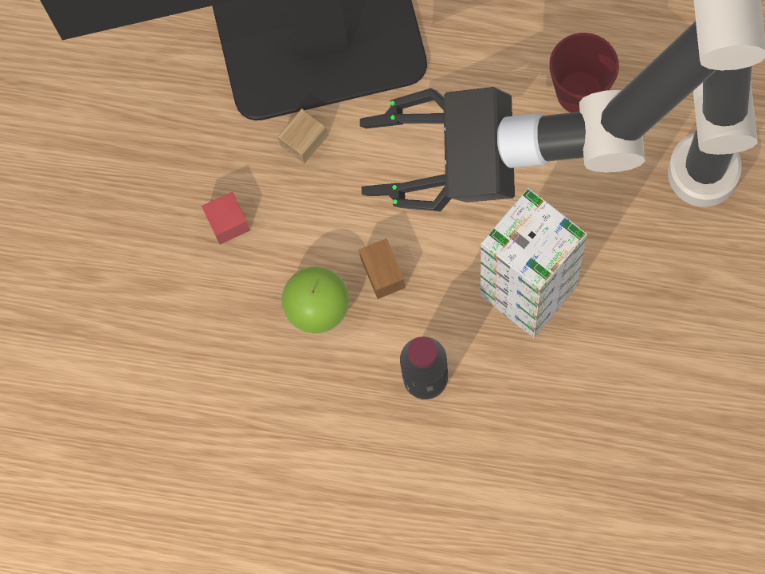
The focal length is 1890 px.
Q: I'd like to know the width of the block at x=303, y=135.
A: Roughly 0.04 metres.
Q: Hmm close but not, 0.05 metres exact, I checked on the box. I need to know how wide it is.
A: 0.05 metres
